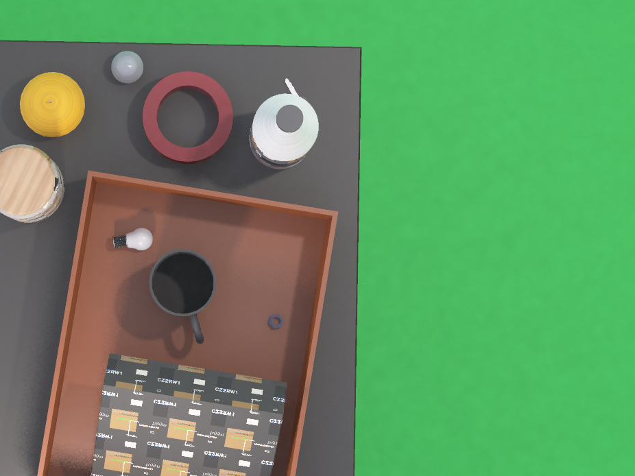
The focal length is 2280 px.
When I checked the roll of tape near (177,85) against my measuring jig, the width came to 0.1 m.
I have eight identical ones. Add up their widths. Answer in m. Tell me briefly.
Going by the figure you gave, it's 0.8 m.
